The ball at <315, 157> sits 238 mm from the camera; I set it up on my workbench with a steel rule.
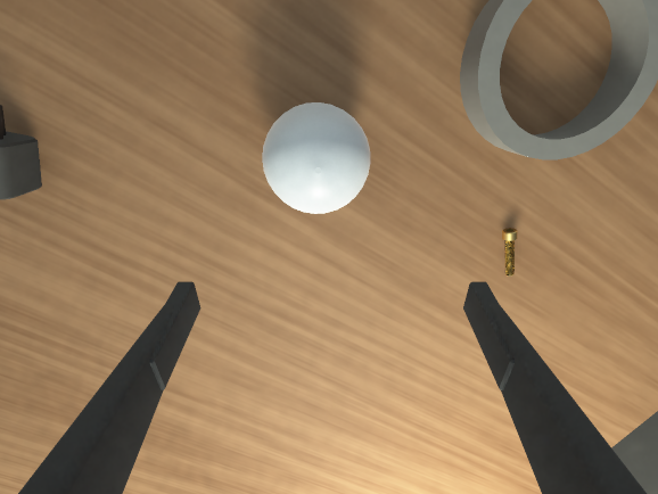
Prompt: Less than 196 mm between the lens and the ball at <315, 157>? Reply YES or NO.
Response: NO

